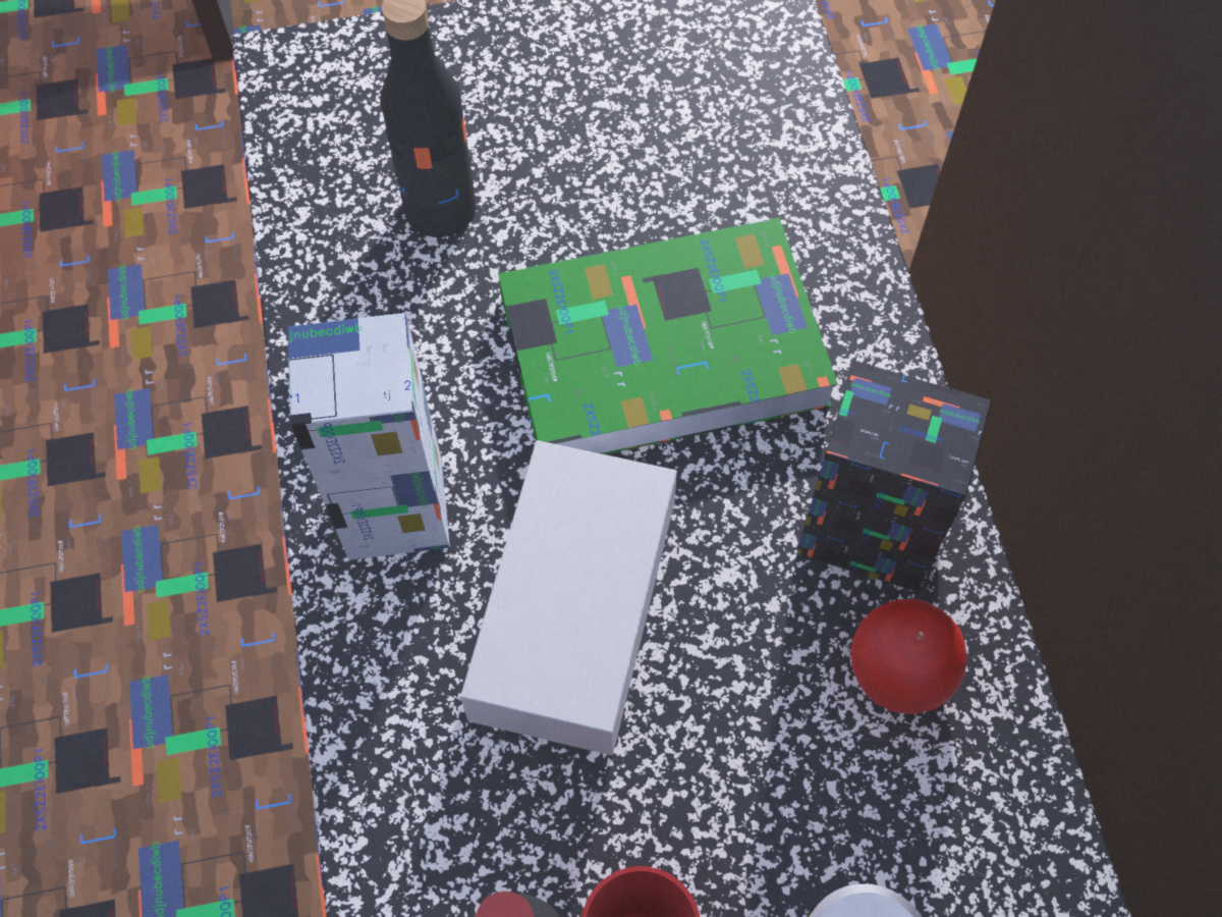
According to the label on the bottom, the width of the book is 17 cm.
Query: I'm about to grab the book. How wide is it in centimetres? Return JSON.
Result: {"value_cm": 17}
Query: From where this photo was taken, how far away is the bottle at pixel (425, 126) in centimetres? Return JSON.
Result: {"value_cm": 113.7}
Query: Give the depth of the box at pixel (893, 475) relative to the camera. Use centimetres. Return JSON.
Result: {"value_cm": 97.2}
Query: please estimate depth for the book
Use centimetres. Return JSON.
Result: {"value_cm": 117.8}
